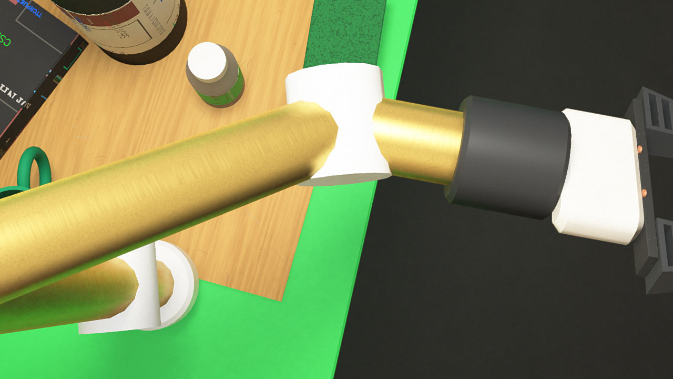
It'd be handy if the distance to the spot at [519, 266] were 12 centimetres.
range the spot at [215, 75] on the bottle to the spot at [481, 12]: 98.8 centimetres
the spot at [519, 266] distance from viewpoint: 156.2 centimetres
